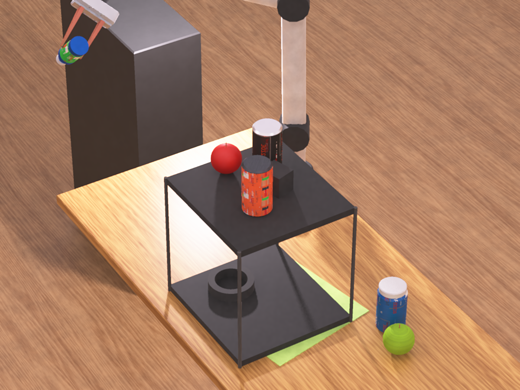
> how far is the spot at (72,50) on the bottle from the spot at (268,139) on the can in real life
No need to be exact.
0.6 m.
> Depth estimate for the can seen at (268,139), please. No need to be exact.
3.8 m.
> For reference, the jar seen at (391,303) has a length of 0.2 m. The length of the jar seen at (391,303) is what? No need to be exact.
0.2 m.
